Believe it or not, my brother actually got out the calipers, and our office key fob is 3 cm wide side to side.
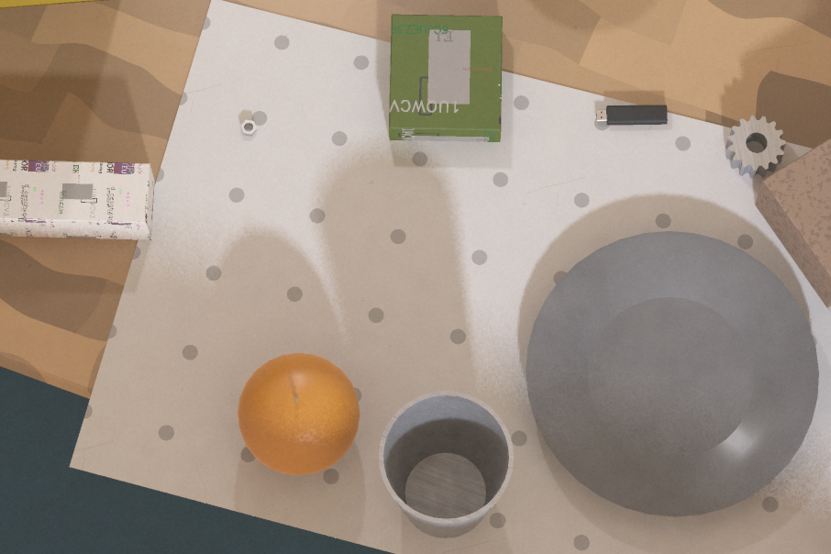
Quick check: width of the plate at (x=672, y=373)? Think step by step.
Depth ≈ 218.9 cm
Opposite edges: (569, 270), (774, 476)
Apparent span = √((774 - 569)² + (476 - 270)²) = 291 px
Focal length ≈ 3330 px
Physical span = depth · apparent span / focal length = 218.9 · 291 / 3330 = 19.1 cm
